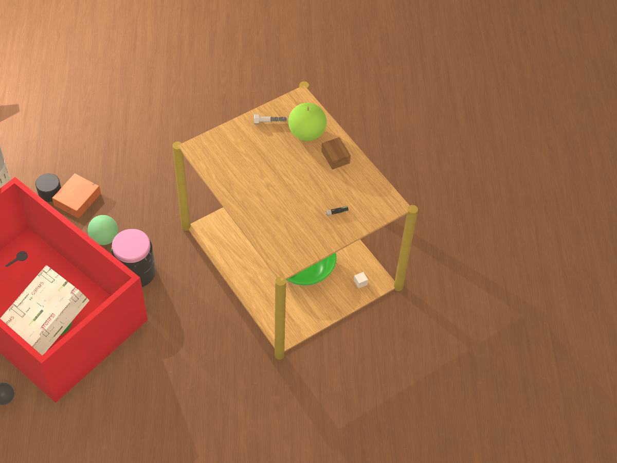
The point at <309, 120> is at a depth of 221 cm.
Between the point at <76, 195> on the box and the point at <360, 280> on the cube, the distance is 67 cm.
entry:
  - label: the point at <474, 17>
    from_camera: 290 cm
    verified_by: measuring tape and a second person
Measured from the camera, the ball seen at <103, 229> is 240 cm away.
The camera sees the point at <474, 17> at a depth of 290 cm.
